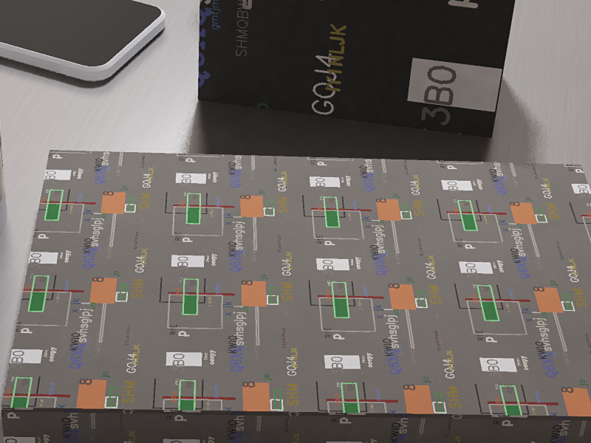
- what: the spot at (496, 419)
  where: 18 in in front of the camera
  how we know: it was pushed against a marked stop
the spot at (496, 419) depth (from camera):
18 in
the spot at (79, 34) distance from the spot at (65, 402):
10.4 in
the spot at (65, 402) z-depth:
17.7 in
